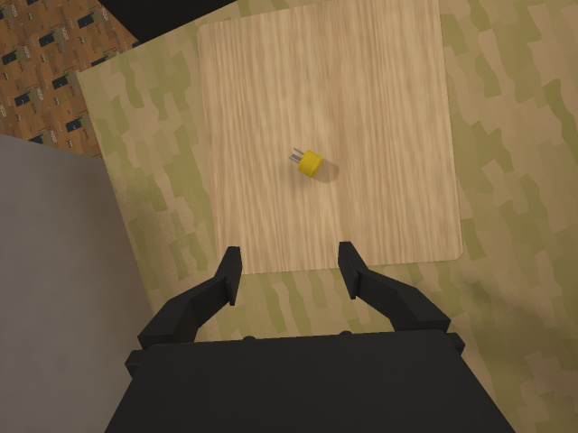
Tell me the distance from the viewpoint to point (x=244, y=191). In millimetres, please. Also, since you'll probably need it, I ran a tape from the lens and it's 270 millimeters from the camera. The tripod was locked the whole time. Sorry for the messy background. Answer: The stated value is 270 millimeters.
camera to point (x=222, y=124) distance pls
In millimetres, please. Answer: The camera is 273 millimeters from point (x=222, y=124).
